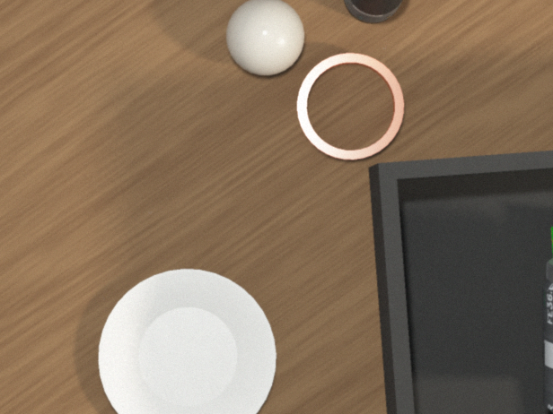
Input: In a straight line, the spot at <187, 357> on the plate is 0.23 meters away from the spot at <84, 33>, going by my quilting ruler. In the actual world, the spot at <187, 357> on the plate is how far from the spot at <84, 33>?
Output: 0.23 meters
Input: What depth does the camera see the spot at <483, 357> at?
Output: 1.32 meters
